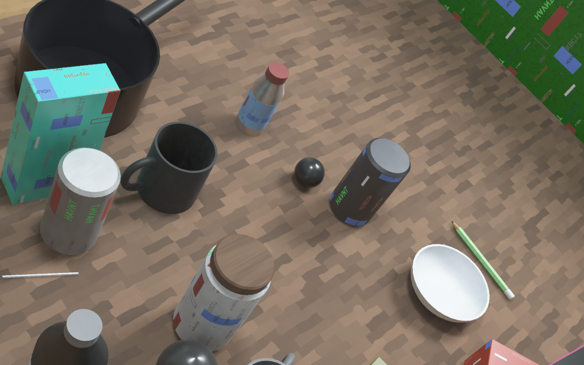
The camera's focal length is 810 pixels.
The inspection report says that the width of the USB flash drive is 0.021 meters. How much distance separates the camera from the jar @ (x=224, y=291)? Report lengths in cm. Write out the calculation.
True size ~ 7.0 cm
Edges: (195, 275), (252, 309)
Apparent size = sqrt((252 - 195)**2 + (309 - 275)**2) = 66 px
Depth = focal length * true size / apparent size = 810 * 7.0 / 66 = 85.9 cm
